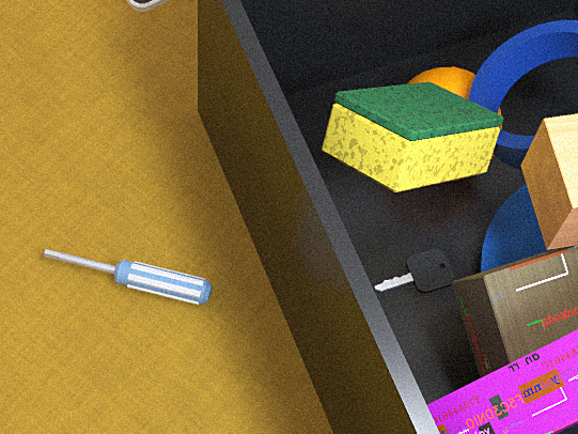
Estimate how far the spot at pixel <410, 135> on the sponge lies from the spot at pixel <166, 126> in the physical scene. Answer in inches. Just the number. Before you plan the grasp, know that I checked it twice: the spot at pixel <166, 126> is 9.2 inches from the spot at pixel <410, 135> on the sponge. 9.2
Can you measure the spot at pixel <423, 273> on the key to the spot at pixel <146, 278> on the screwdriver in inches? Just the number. 7
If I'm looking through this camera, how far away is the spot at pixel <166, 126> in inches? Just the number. 30.4
